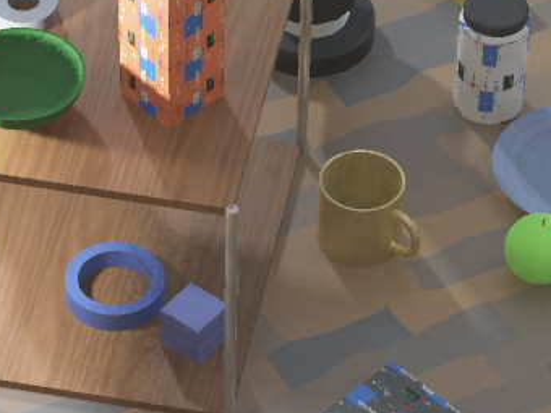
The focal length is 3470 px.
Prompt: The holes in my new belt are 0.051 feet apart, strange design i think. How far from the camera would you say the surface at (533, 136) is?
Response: It's about 12.2 feet away.

